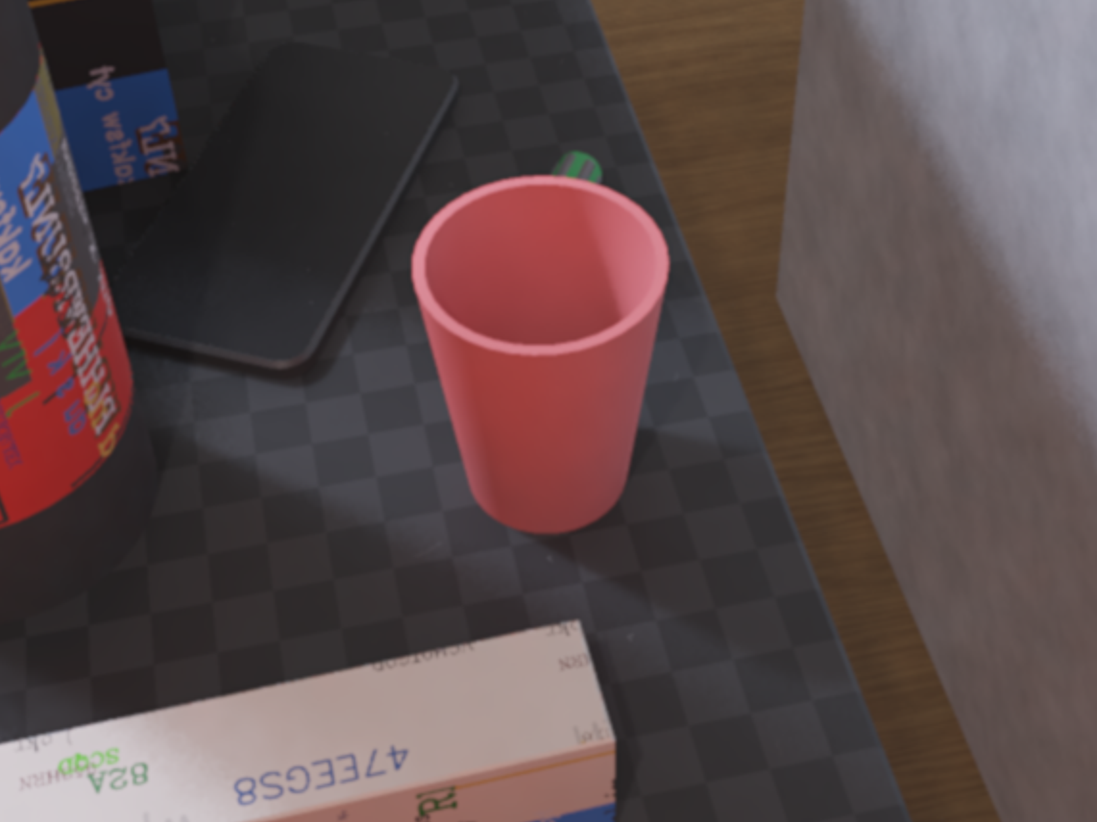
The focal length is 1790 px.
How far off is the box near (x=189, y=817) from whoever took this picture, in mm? About 403 millimetres.
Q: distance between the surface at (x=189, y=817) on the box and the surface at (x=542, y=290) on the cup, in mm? About 180 millimetres.
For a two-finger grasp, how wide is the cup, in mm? About 60 millimetres.
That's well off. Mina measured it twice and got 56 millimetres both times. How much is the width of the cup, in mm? 56 millimetres.
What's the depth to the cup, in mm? About 480 millimetres.
